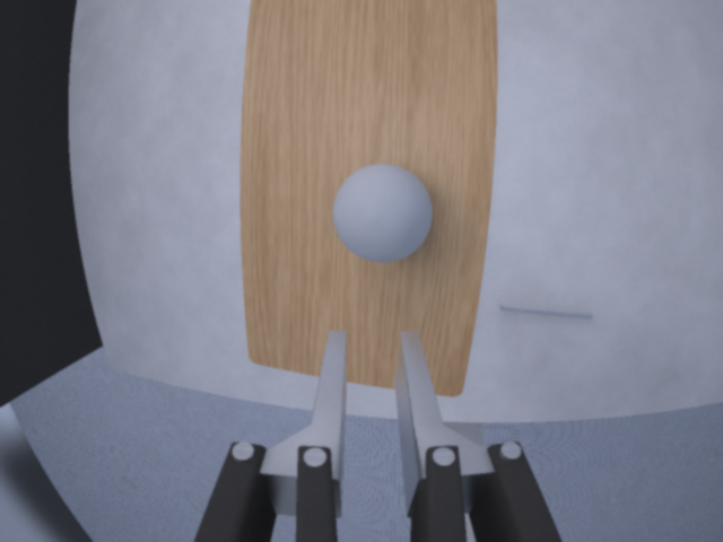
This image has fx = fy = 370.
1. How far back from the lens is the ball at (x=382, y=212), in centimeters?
21.1 cm
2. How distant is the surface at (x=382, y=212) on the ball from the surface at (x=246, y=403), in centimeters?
151.6 cm
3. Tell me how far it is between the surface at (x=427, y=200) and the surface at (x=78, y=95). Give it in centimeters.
43.7 cm
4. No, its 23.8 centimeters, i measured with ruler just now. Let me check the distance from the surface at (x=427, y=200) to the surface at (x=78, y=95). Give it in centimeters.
23.8 cm
